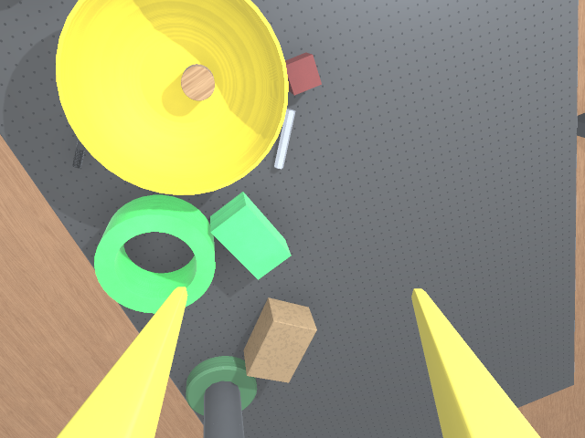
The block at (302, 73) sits 366 mm from the camera.
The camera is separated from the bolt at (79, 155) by 376 mm.
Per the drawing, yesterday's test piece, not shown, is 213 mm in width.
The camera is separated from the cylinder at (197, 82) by 354 mm.
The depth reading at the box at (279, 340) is 471 mm.
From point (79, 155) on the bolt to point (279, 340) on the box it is 284 mm.
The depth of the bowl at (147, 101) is 373 mm.
